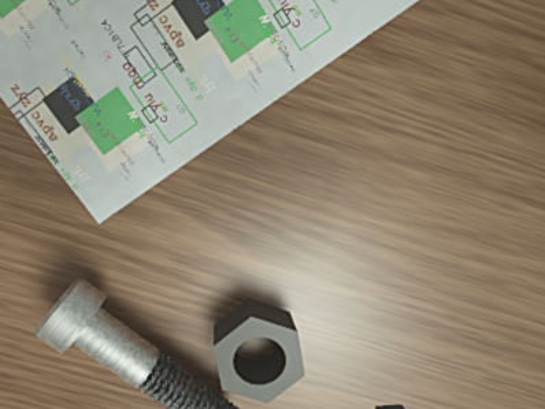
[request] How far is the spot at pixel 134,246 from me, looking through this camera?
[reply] 19.1 cm
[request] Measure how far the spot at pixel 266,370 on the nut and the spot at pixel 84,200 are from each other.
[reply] 11.9 cm
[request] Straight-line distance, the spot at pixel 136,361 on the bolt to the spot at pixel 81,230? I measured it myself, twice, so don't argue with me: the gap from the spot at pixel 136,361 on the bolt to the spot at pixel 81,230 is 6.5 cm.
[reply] 6.5 cm
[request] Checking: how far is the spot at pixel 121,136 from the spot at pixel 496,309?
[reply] 20 cm
